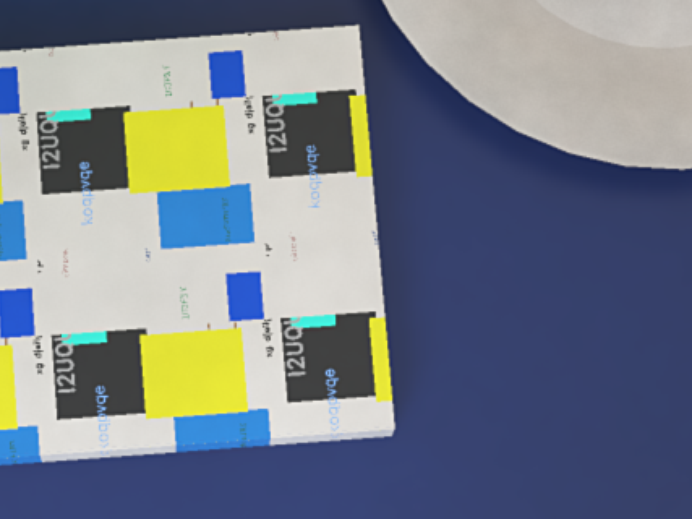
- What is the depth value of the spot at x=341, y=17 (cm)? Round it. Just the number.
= 133
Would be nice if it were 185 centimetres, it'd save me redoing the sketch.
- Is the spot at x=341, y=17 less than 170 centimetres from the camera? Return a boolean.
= true
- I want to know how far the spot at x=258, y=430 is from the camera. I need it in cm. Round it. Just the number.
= 128
